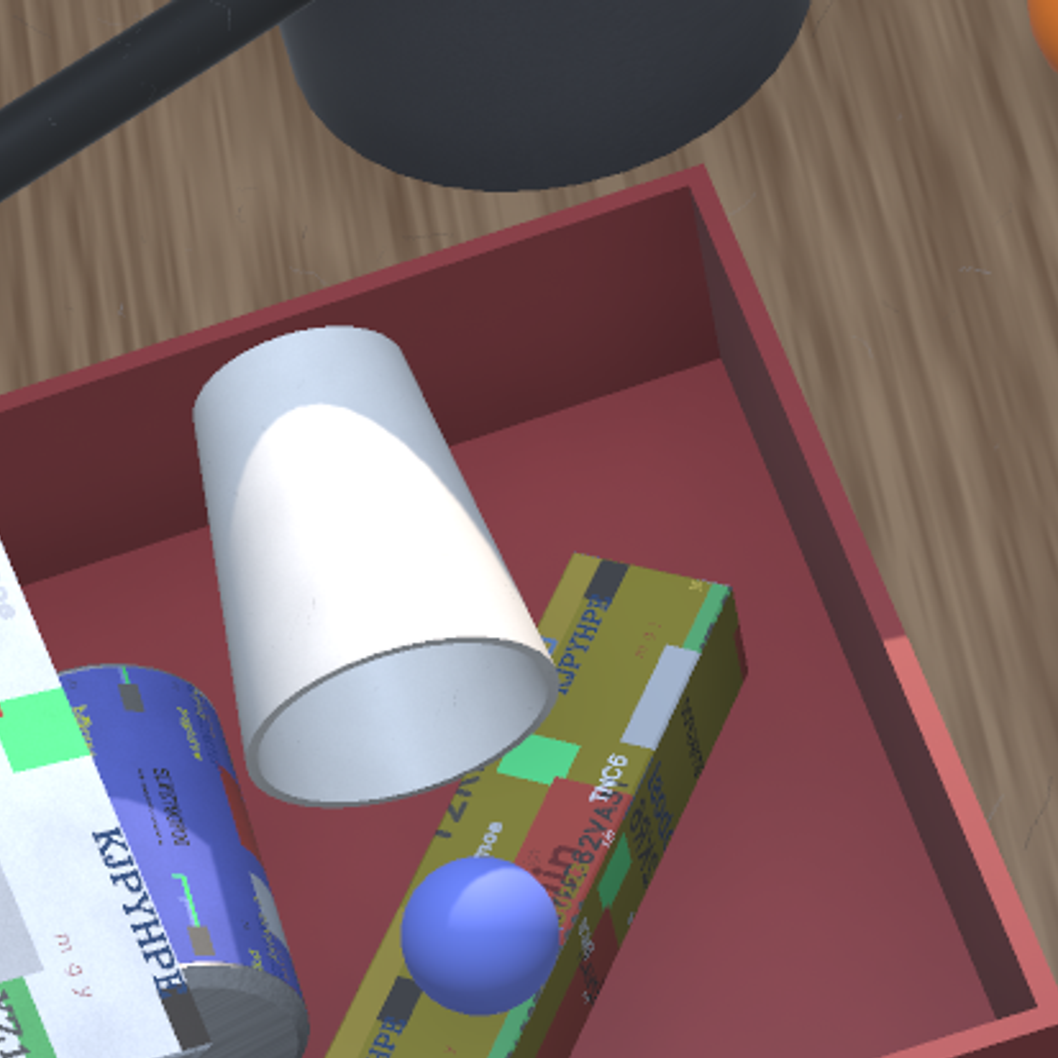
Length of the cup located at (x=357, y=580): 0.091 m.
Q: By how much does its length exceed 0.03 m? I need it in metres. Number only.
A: 0.061
